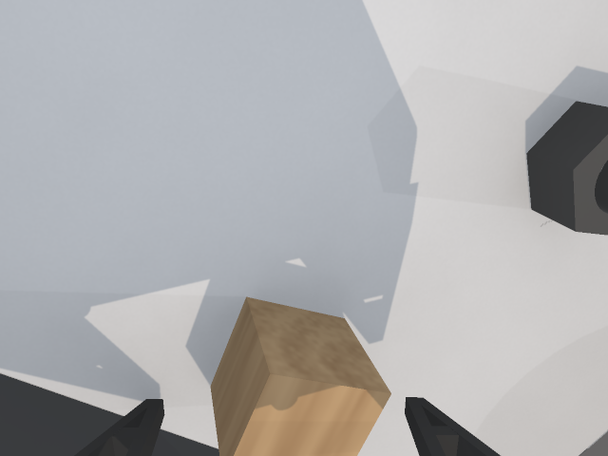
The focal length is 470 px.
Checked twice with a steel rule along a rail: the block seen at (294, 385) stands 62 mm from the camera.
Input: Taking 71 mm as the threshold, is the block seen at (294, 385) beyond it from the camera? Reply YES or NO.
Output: NO
